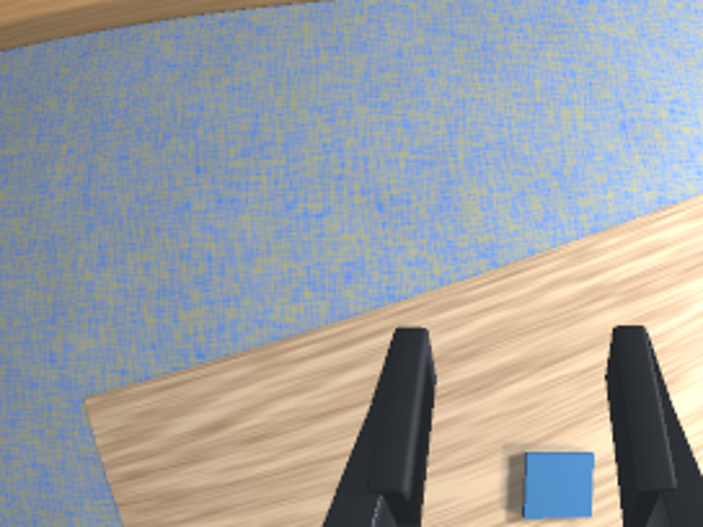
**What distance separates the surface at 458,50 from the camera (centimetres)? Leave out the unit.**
46.1

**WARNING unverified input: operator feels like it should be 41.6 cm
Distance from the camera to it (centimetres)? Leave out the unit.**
46.1

